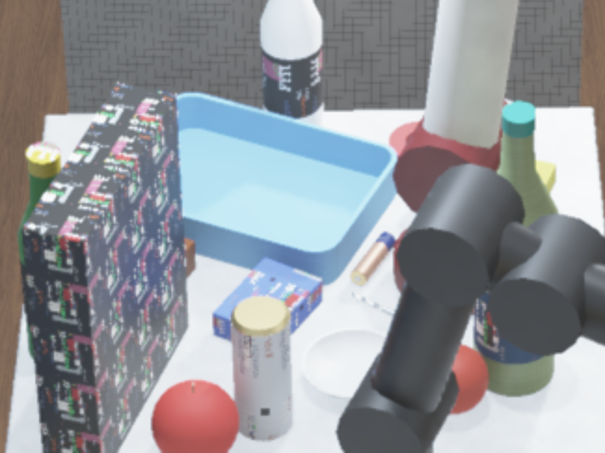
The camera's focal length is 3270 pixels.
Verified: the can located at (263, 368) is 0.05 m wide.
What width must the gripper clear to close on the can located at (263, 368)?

0.05 m, going by the figure you gave.

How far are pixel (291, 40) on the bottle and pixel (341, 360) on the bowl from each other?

Straight line: 0.34 m.

